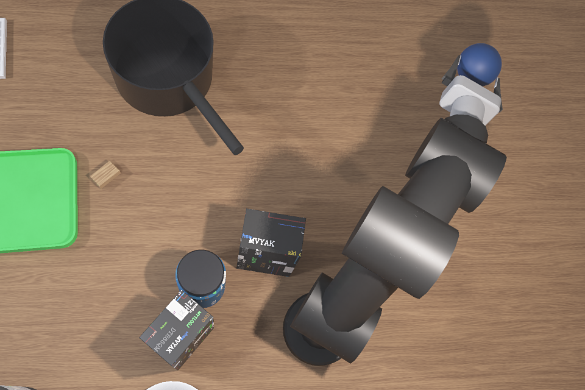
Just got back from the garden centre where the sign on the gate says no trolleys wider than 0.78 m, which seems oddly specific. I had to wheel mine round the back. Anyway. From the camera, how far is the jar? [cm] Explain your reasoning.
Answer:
True span ≈ 8.8 cm
Edge pixels: (180, 260), (224, 291)
Apparent span = √((224 - 180)² + (291 - 260)²) = 54 px
Focal length ≈ 610 px
Distance = focal length · true span / apparent span = 610 · 8.8 / 54 = 99.4 cm
